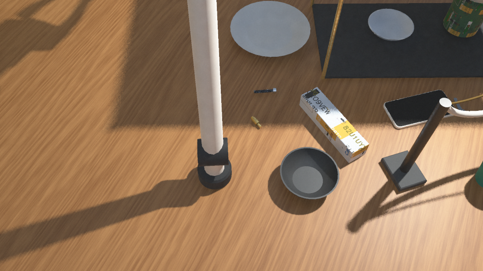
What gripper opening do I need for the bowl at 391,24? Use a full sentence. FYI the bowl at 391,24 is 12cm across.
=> The true width of the bowl at 391,24 is 12cm.
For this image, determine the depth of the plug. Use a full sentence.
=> Along the camera's viewing axis, the plug is 107.6cm out.
